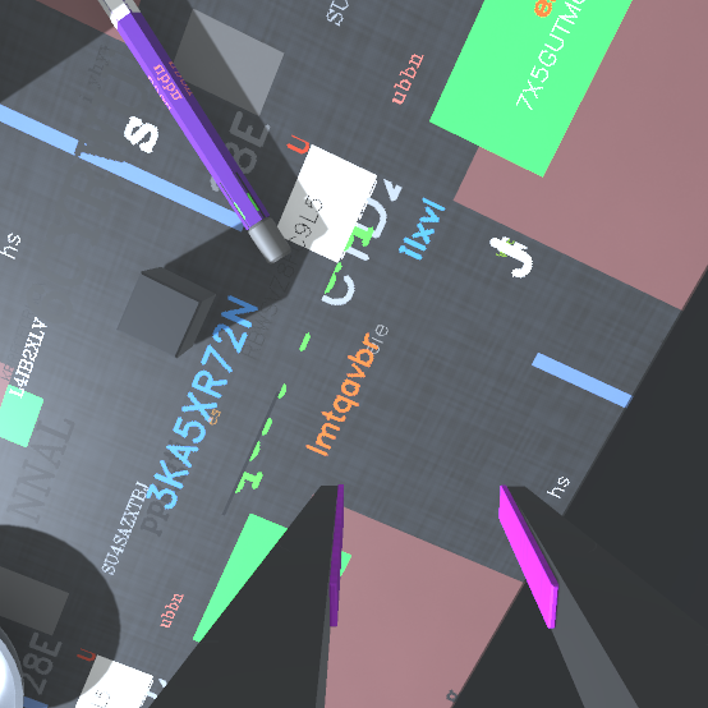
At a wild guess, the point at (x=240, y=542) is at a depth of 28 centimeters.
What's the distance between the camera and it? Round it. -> ~24 centimeters
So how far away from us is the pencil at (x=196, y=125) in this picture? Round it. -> ~20 centimeters
